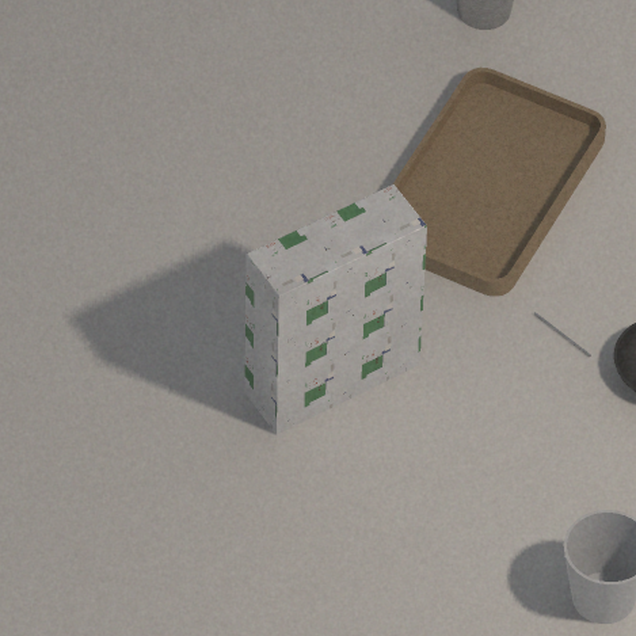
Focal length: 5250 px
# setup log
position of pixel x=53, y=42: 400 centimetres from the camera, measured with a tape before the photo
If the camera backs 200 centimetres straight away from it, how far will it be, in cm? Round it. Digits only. 600
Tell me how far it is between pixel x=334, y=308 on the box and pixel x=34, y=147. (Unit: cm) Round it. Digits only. 35
